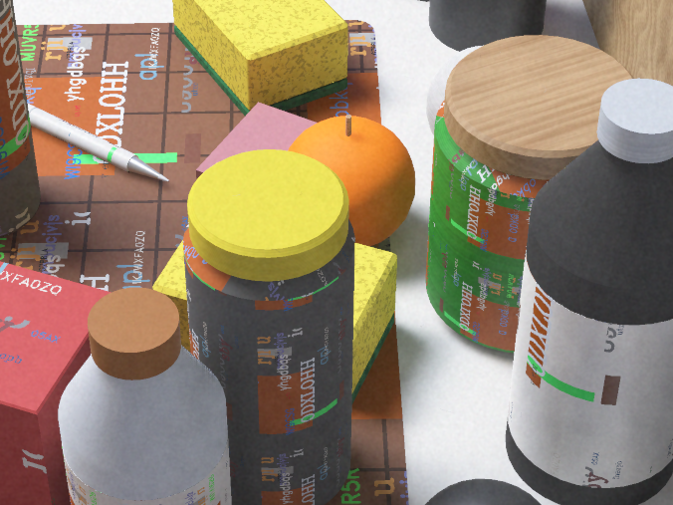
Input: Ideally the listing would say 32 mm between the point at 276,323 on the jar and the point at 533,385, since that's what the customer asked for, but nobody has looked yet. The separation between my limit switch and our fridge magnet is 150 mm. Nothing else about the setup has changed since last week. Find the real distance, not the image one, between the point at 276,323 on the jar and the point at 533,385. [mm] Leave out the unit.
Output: 117
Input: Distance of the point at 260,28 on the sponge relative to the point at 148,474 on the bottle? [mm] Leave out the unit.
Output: 333
